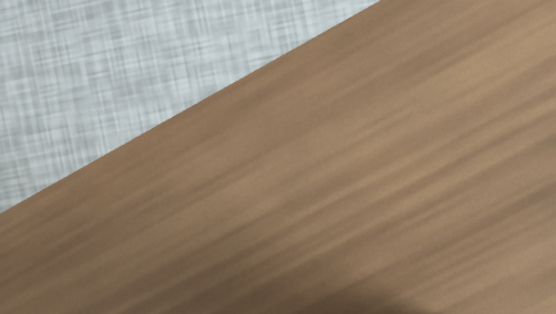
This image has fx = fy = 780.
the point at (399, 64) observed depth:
27 centimetres
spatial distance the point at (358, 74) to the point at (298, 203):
5 centimetres
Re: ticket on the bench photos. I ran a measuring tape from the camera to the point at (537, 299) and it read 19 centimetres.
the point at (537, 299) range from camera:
19 centimetres
